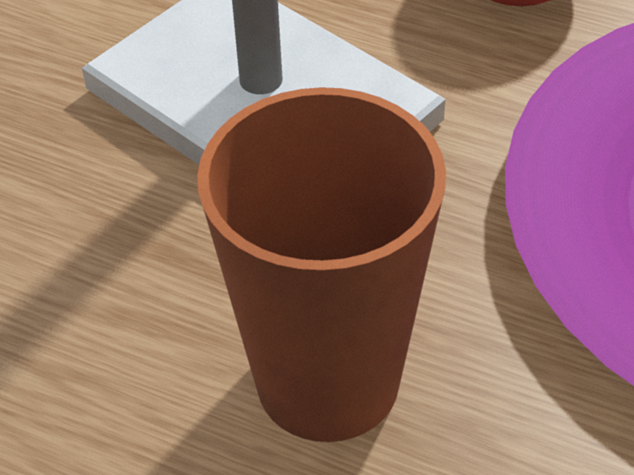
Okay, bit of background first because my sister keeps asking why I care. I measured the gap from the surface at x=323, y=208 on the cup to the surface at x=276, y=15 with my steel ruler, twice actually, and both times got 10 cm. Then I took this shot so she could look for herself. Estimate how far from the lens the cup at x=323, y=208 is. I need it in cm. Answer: 39.2
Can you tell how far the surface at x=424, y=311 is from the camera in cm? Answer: 43.5
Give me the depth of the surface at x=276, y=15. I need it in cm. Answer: 46
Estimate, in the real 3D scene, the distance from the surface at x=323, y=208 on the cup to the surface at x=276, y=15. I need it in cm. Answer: 10
